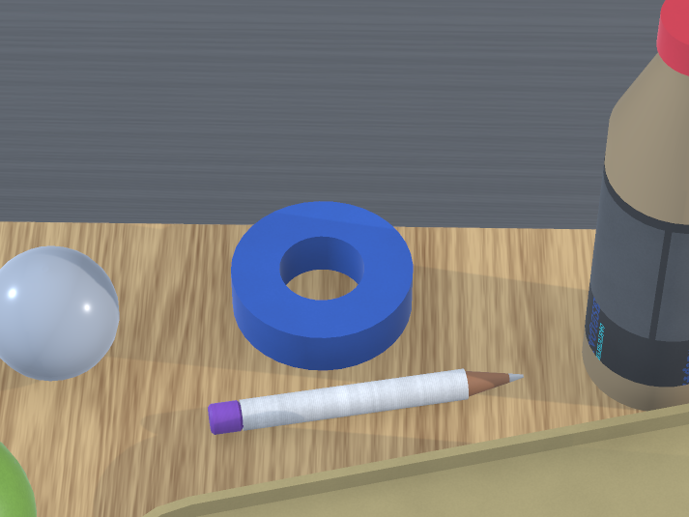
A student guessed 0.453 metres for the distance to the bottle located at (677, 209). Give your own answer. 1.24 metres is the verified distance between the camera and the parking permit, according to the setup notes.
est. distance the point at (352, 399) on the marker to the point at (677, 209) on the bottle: 0.146 metres.
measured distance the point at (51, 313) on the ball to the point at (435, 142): 0.518 metres.
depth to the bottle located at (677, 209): 0.801 metres.
